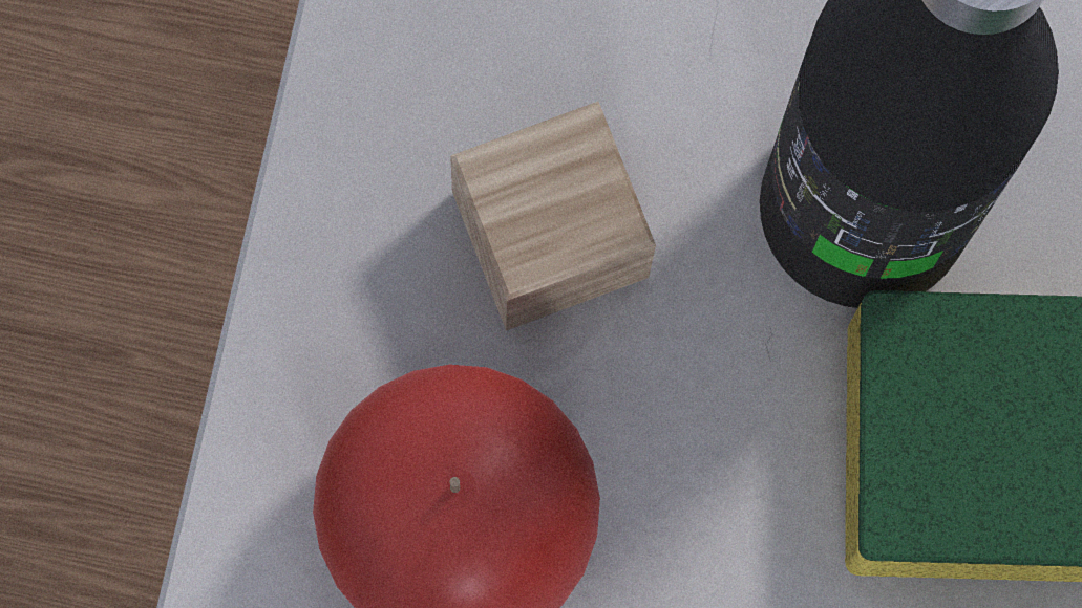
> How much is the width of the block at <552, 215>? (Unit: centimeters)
4.6
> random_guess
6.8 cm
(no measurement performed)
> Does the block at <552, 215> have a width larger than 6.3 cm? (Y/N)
N
